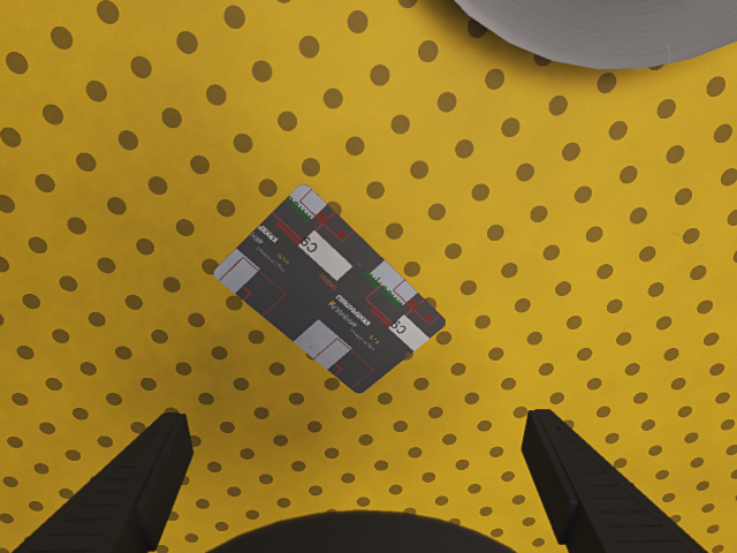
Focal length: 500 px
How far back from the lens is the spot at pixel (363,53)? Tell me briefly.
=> Depth: 6.7 in.
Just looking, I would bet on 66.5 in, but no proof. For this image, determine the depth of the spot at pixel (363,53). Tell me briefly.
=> Around 6.7 in.
